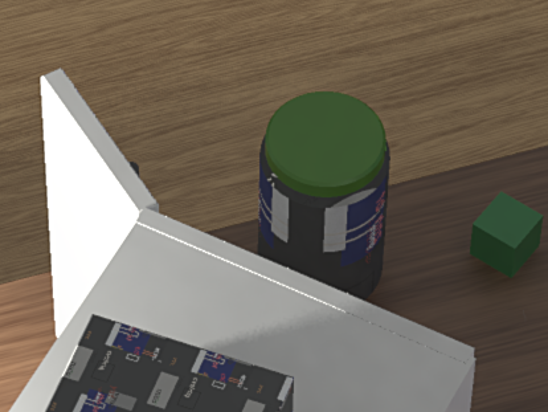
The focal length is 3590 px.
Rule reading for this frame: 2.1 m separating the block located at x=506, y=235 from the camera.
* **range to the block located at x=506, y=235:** 2.1 m
